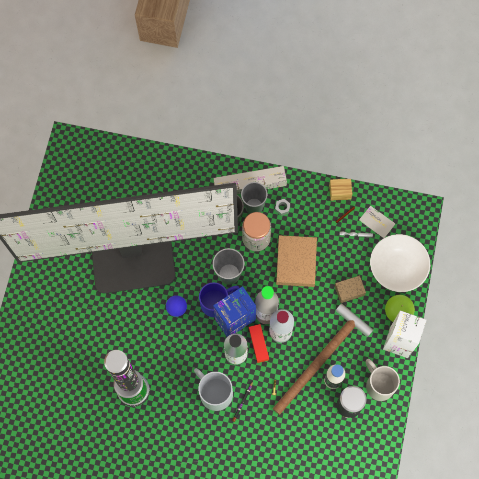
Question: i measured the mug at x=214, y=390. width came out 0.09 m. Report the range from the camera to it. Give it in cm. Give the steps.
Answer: Real span ≈ 9.0 cm (from the question)
Edge pixels: (198, 391), (231, 384)
Span in pixels = √((231 − 198)² + (391 − 384)²) = 34 px
Focal length ≈ 1050 px
Distance = focal length × real span ÷ span in pixels = 1050 × 9.0 ÷ 34 = 277.9 cm
